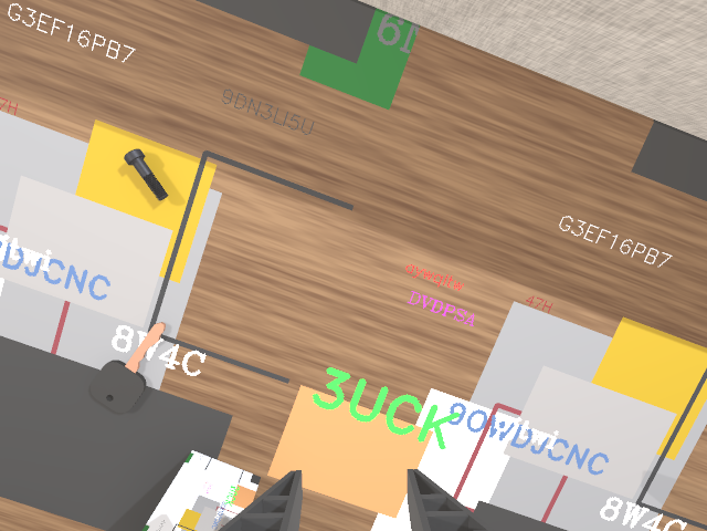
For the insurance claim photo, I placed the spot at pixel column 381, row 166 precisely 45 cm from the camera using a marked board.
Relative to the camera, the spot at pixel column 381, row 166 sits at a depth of 45 cm.
